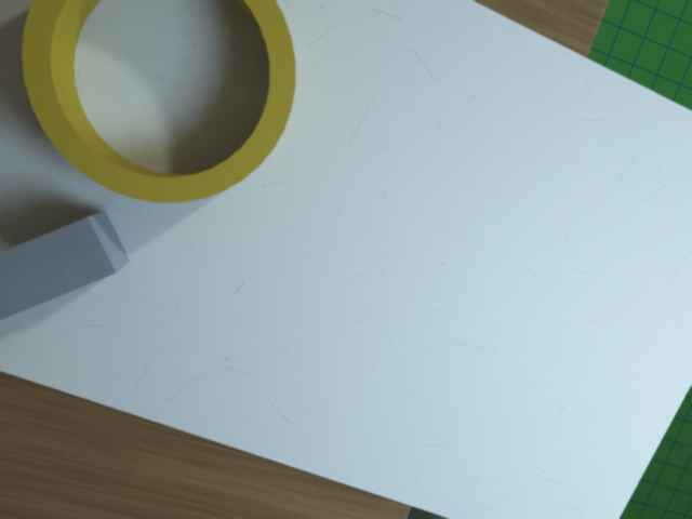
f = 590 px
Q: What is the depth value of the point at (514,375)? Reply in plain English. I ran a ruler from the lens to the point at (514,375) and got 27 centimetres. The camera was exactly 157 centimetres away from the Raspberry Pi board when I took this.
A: 27 centimetres from the camera.
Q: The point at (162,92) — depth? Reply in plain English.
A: The depth is 23 centimetres.
